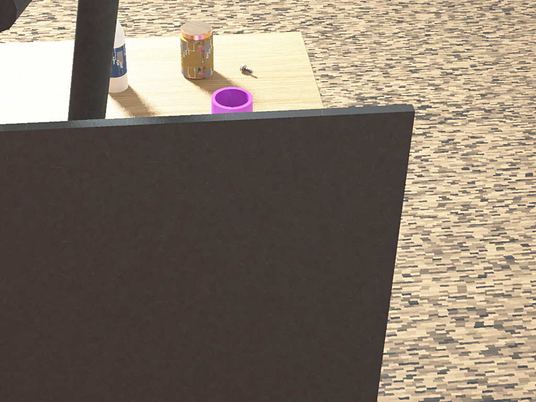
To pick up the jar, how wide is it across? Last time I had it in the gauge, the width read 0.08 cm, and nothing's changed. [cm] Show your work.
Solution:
0.08 cm can't be right, so I'll go by the picture.
Depth ≈ 231.4 cm
Endpoints: (180, 50), (213, 50)
Apparent size = 213 − 180 = 33 px
Focal length ≈ 1000 px
Real size = depth × apparent size ÷ focal length = 231.4 × 33 ÷ 1000 = 7.6 cm
